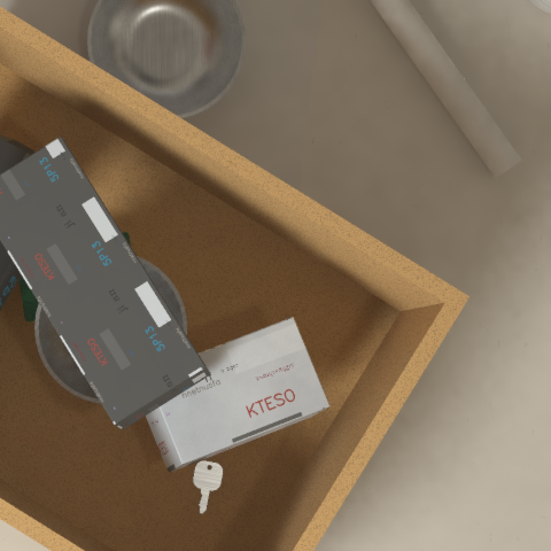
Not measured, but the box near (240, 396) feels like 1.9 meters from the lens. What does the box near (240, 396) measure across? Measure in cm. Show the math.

Distance: about 171.0 cm
Endpoints: (213, 348), (249, 440)
Apparent size = sqrt((249 - 213)^2 + (440 - 348)^2) = 99 px
Focal length: about 2370 px
True size = distance * apparent size / focal length = 171.0 * 99 / 2370 = 7.1 cm
